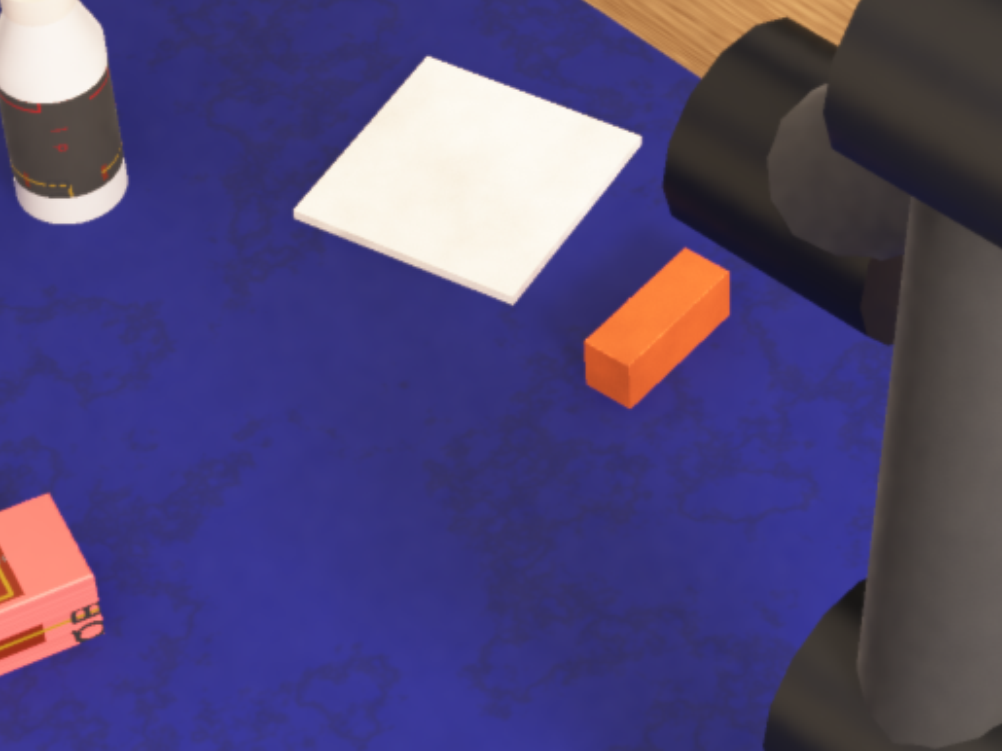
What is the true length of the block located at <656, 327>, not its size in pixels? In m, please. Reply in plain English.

0.07 m end to end.

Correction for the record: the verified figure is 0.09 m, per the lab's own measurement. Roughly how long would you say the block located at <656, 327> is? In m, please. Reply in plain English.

0.09 m, going by the figure you gave.

